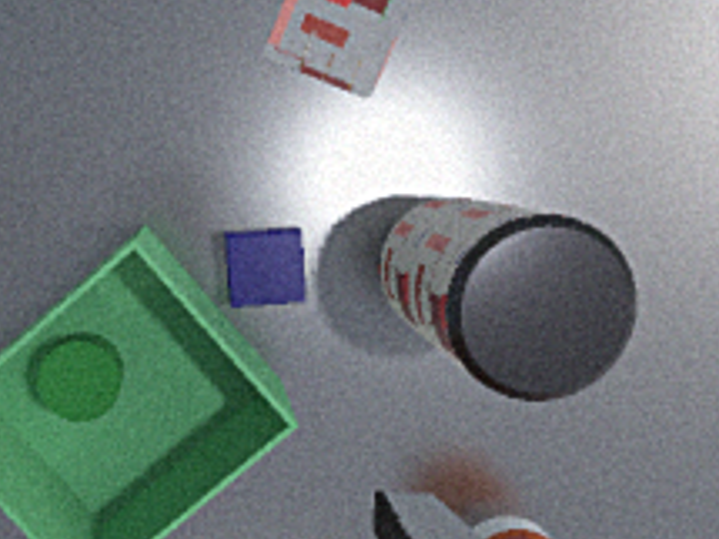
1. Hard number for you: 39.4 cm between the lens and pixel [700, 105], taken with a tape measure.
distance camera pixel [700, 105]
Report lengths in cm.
39.4 cm
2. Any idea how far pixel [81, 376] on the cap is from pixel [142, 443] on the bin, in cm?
4.4 cm
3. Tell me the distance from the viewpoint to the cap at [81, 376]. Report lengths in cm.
34.2 cm
